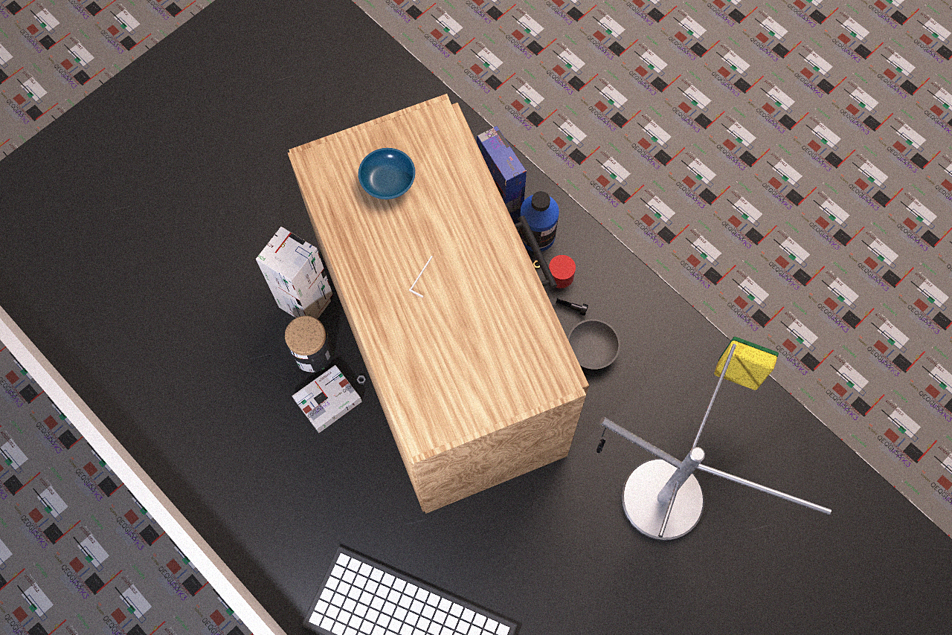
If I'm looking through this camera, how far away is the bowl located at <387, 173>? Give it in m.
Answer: 1.54 metres.
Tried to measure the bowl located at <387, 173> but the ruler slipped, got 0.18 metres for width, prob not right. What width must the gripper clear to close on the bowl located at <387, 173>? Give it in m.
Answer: 0.08 metres.
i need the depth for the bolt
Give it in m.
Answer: 1.83 metres.
